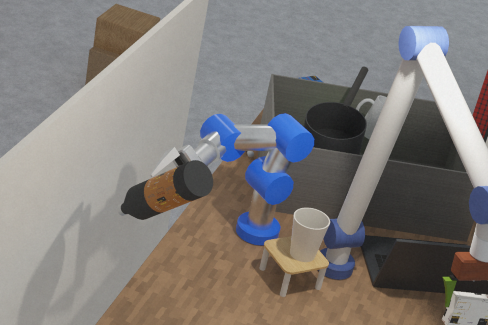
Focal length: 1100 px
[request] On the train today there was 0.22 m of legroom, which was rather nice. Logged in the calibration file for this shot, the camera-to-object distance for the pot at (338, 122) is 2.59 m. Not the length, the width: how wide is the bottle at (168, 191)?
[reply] 0.07 m.
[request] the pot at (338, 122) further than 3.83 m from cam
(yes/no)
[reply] No.
